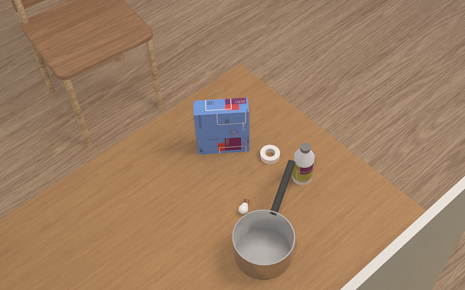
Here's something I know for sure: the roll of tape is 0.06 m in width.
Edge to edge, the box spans 0.16 m.
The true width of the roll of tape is 0.06 m.
